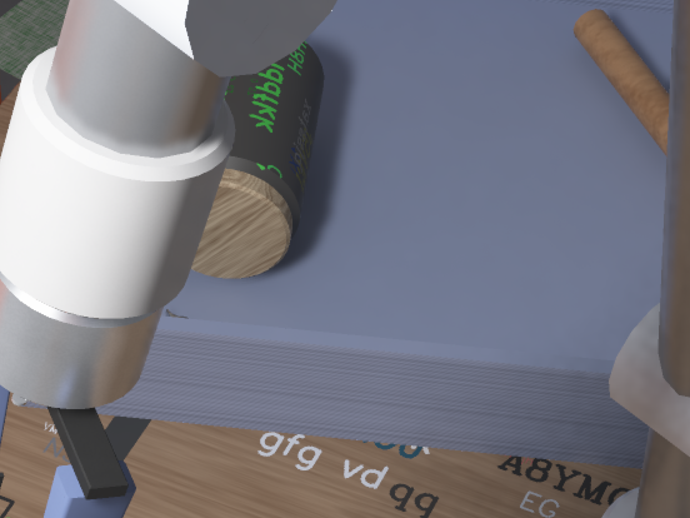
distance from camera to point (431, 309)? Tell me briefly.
Looks like 1.5 meters.
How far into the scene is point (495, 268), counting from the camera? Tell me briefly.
1.6 meters, roughly.
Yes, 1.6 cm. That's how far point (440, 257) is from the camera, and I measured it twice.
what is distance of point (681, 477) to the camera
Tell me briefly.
About 1.3 meters.
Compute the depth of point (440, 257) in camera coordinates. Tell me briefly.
That 1.6 cm doesn't fit this picture. I'd estimate 1.6 meters.
